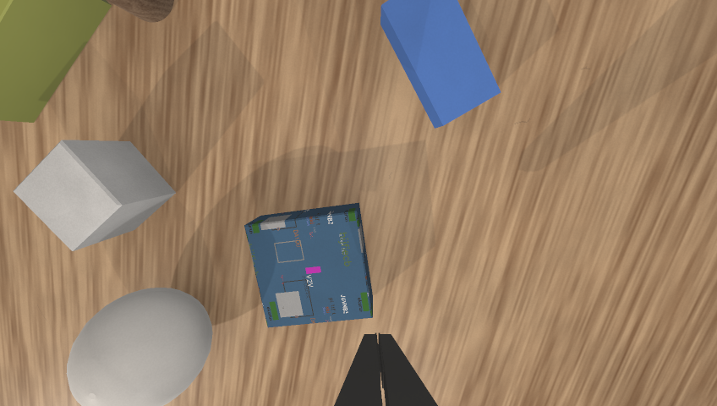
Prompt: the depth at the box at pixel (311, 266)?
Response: about 0.16 metres

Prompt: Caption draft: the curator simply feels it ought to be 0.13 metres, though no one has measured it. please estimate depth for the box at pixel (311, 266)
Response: about 0.16 metres

